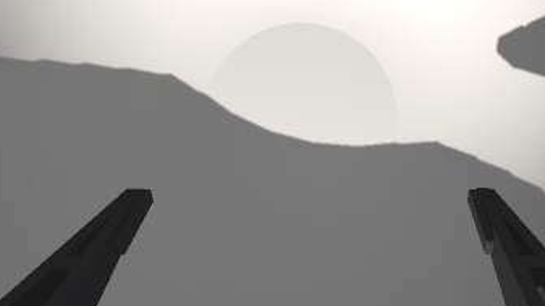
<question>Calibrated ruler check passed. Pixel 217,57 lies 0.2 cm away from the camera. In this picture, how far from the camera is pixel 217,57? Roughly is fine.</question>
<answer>That 0.2 cm doesn't fit this picture. I'd estimate 0.2 m.</answer>
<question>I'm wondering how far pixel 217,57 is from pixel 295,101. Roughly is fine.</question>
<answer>0.04 m</answer>
